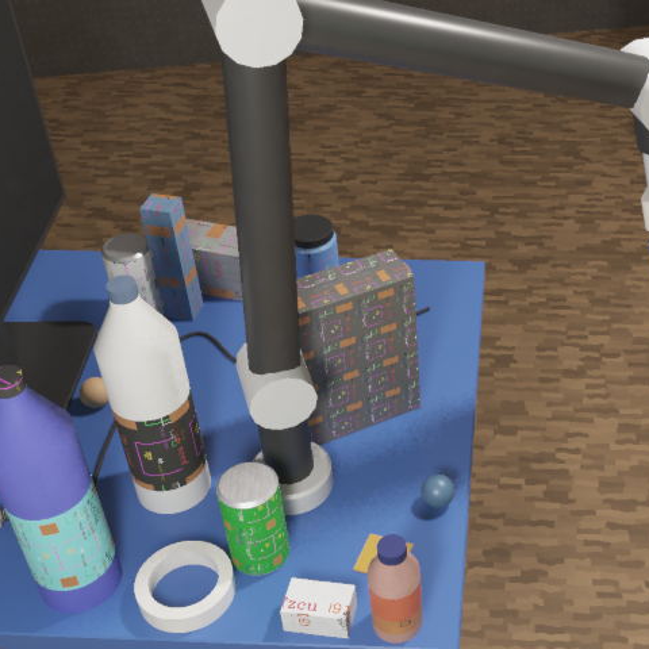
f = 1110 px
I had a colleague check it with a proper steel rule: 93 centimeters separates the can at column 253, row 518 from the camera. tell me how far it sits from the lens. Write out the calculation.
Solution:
Distance ≈ 93.0 cm (from the question)
So the depth is 93.0 cm.
